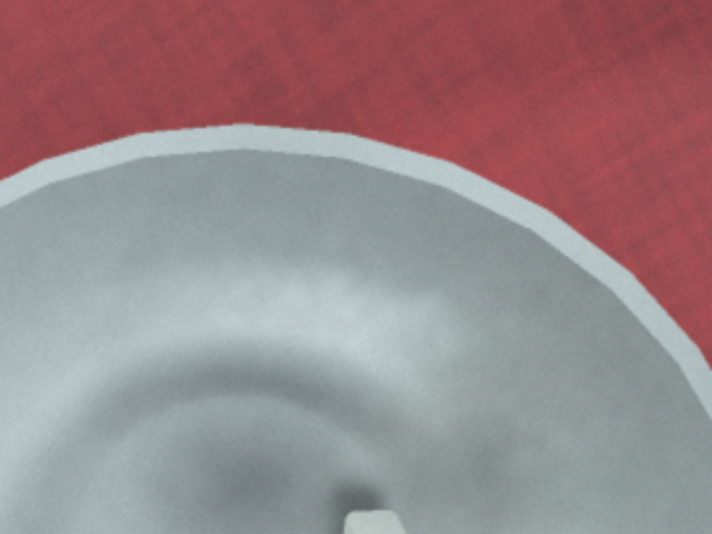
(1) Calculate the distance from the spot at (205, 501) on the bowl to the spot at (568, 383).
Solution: 6.8 centimetres
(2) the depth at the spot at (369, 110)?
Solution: 13.8 centimetres
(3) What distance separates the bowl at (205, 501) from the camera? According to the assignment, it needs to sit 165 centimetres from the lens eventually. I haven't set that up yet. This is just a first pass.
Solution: 13.4 centimetres
